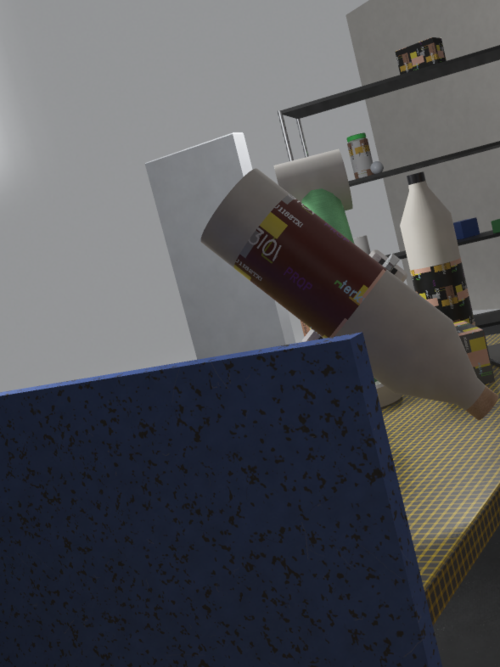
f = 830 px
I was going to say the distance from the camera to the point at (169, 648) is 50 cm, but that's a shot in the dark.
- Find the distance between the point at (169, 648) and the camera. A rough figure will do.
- About 68 cm from the camera.
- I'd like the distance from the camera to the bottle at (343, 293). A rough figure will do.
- 74 cm or so.
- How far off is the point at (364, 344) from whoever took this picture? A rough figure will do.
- That's 54 cm.
